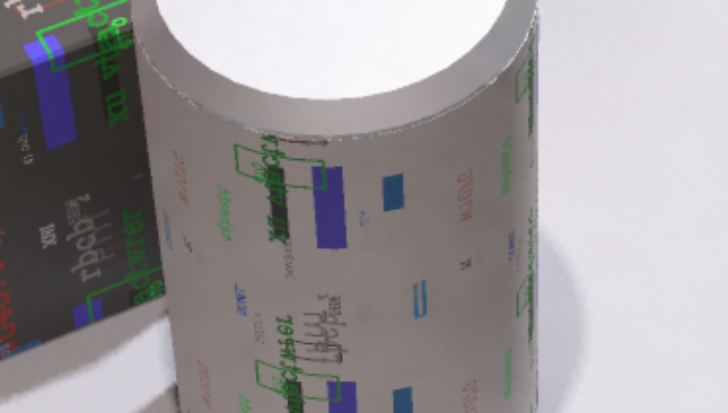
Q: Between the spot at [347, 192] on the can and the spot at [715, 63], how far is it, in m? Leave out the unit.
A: 0.177
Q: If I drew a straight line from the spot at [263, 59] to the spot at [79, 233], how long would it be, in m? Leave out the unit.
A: 0.113
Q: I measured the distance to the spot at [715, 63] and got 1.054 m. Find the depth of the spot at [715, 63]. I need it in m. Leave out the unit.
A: 1.054
